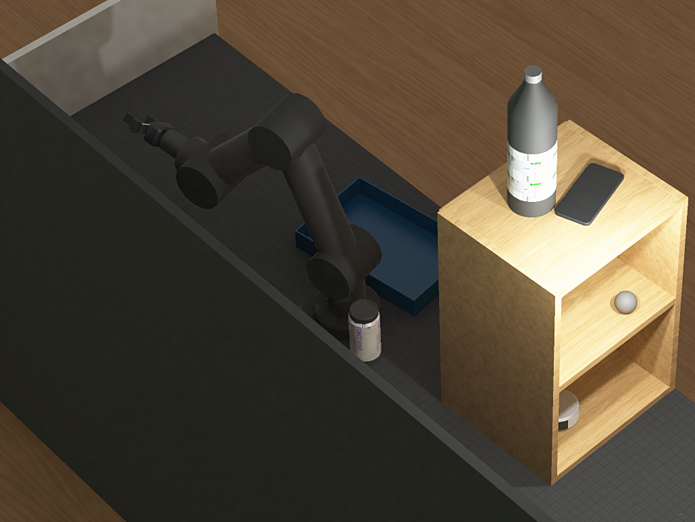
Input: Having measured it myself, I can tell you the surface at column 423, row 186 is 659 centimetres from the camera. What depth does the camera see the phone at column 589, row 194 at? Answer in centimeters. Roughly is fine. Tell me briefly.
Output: Depth: 491 centimetres.
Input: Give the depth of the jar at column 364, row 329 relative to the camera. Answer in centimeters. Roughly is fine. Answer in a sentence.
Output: It's 528 centimetres away.
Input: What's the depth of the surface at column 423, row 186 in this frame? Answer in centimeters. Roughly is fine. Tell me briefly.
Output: 659 centimetres from the camera.
